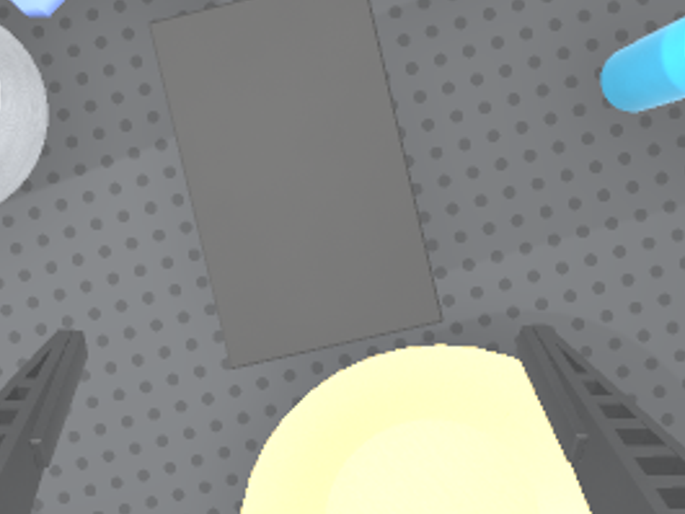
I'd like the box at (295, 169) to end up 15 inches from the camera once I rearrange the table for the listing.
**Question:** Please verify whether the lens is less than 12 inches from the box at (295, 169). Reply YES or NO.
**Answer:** YES.

